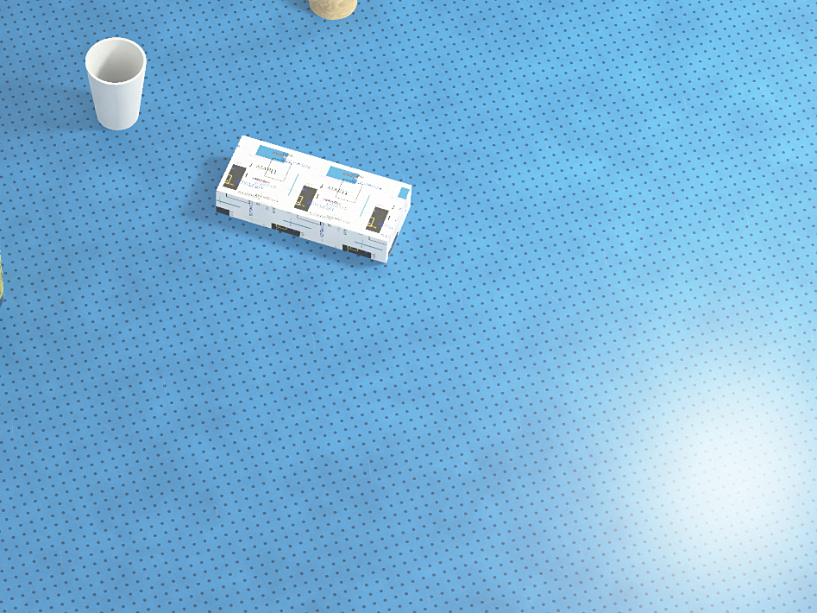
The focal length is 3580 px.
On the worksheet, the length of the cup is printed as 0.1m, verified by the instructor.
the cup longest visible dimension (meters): 0.1
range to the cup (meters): 3.9
